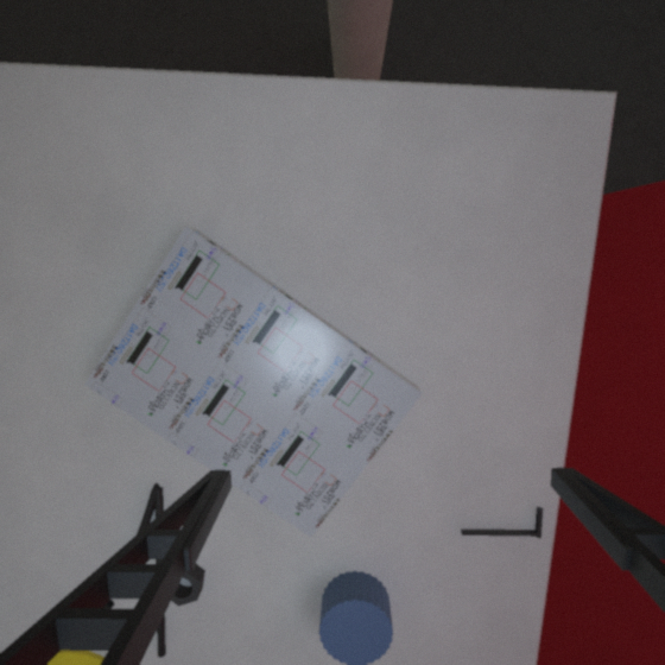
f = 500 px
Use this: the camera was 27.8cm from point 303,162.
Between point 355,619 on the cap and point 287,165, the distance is 26.6cm.
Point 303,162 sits 27.8cm from the camera.
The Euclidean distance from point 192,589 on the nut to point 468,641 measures 18cm.
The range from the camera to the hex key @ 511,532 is 30.5cm.
